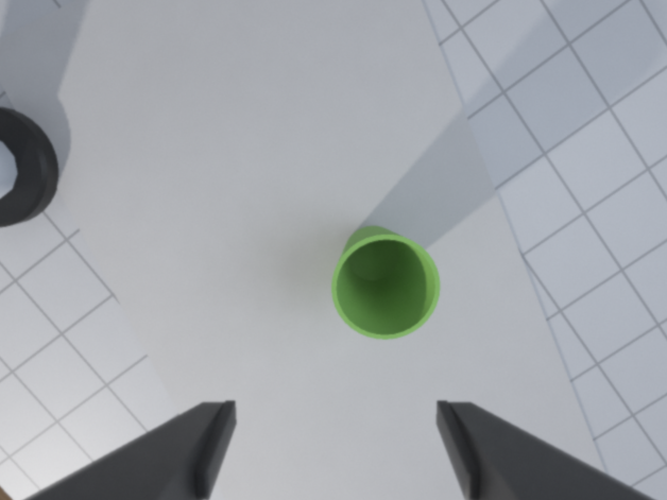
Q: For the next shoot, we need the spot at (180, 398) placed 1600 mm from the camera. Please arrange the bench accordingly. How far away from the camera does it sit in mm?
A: roughly 449 mm
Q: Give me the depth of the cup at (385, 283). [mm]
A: roughly 414 mm
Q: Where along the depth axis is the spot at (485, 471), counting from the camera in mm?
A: roughly 83 mm
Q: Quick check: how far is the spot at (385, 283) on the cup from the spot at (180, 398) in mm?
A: roughly 196 mm
